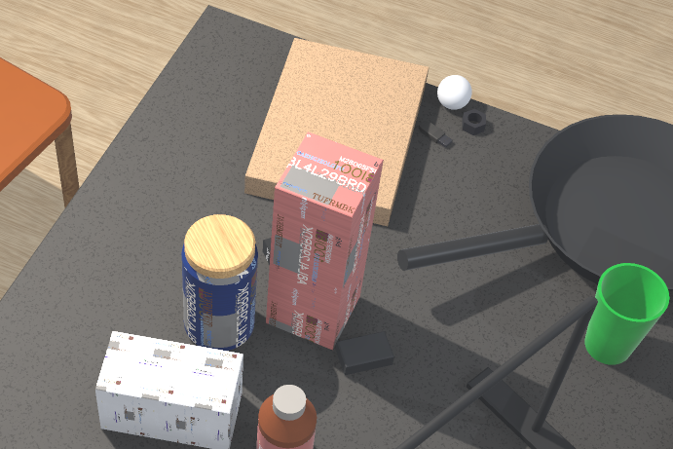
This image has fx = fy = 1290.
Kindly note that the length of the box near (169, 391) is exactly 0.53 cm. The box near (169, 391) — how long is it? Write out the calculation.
0.53 cm can't be right, so I'll go by the picture.
Distance from the camera ≈ 120.5 cm
Opposite edges: (98, 378), (239, 403)
Size in the image = √((239 − 98)² + (403 − 378)²) = 143 px
True size = distance from the camera × size in the image ÷ focal length = 120.5 × 143 ÷ 1290 = 13.4 cm
